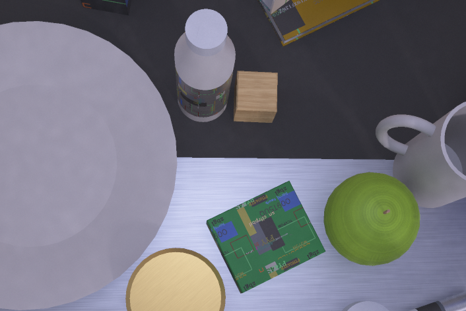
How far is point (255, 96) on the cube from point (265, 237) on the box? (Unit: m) 0.125 meters
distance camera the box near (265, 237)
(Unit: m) 0.528 meters
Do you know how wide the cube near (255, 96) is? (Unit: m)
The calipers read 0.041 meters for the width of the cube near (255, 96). 0.041 meters
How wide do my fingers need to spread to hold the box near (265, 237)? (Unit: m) 0.091 meters
